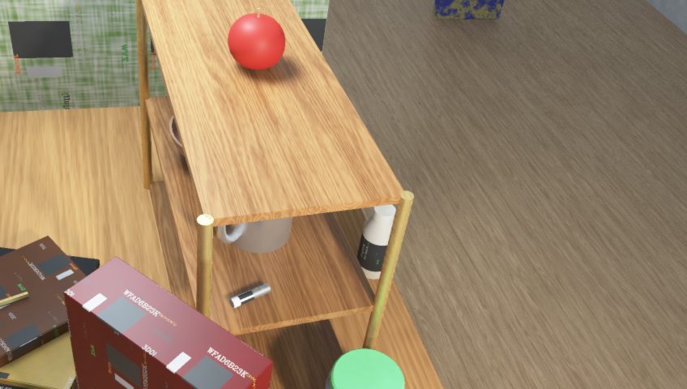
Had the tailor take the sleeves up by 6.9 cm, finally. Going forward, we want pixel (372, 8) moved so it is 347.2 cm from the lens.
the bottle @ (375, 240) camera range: 98.3 cm.
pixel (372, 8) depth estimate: 323.1 cm.
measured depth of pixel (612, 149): 261.1 cm.
